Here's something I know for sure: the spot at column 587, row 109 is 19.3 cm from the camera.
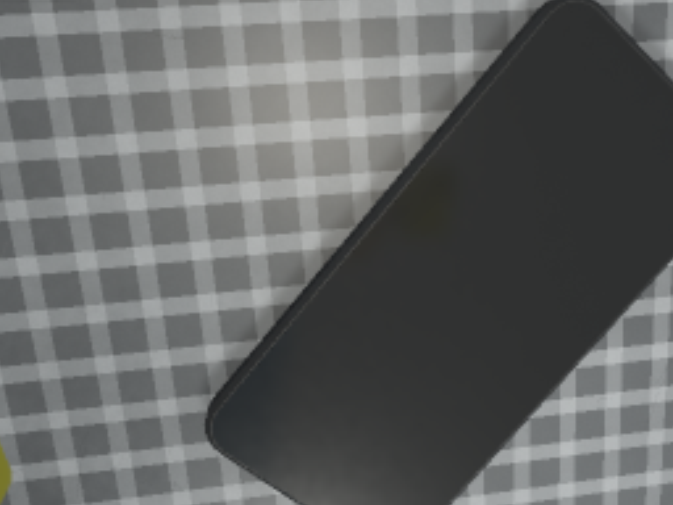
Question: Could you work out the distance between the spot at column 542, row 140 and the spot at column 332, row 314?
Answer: The Euclidean distance from the spot at column 542, row 140 to the spot at column 332, row 314 measures 7 cm.

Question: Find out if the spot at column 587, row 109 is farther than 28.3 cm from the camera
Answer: no

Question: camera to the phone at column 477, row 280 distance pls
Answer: The depth at the phone at column 477, row 280 is 20.1 cm.

